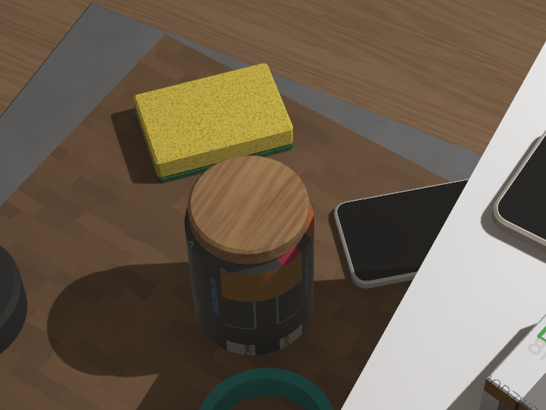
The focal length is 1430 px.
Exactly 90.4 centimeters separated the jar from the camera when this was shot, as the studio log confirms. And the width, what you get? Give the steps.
Distance from the camera = 90.4 cm (from the question)
Endpoints: (188, 255), (313, 255)
Size in pixels = 313 - 188 = 125 px
True size = distance from the camera * size in pixels / focal length = 90.4 * 125 / 1430 = 7.9 cm
